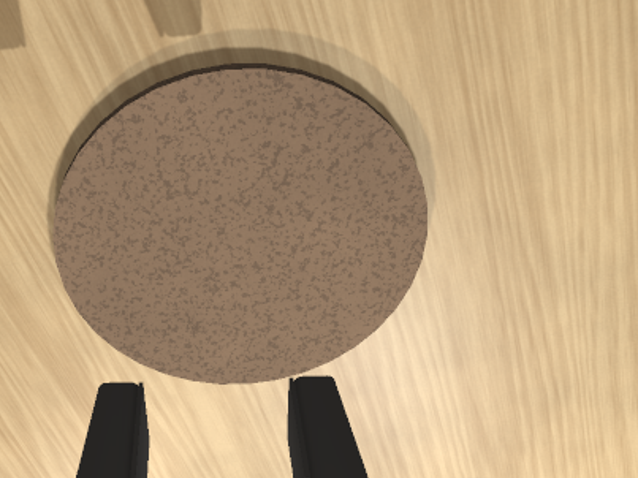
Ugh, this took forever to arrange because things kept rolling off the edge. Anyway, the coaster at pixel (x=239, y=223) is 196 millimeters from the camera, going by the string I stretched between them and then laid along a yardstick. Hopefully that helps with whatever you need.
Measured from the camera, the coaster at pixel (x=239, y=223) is 196 millimeters away.
